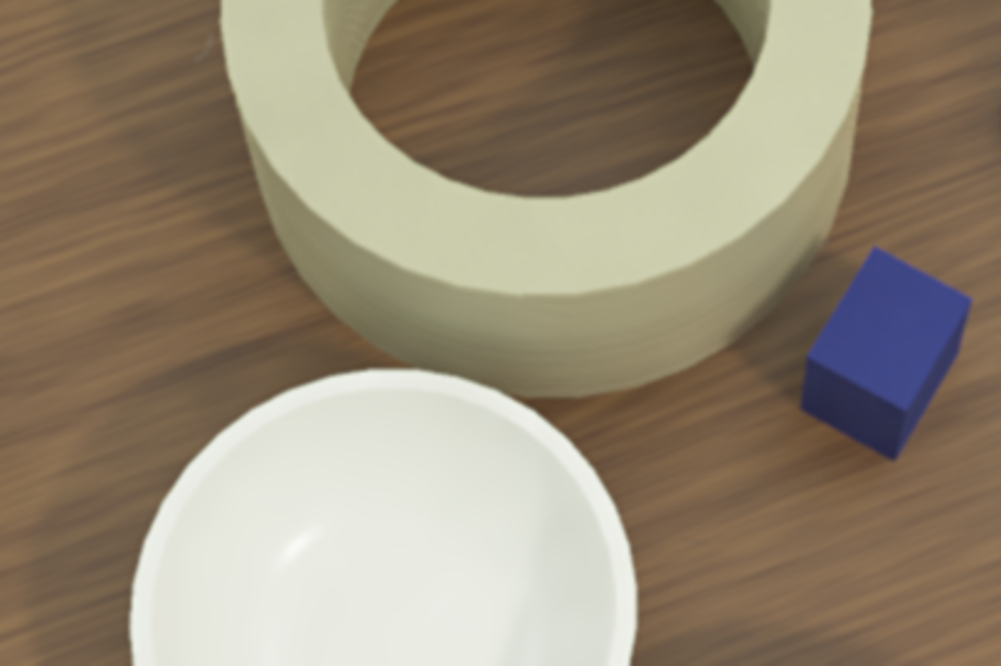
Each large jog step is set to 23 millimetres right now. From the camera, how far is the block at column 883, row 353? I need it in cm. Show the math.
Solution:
True span ≈ 2.2 cm
Edges: (829, 321), (938, 384)
Span in pixels = √((938 − 829)² + (384 − 321)²) = 126 px
Focal length ≈ 3080 px
Distance from the camera = focal length × true span ÷ span in pixels = 3080 × 2.2 ÷ 126 = 53.8 cm
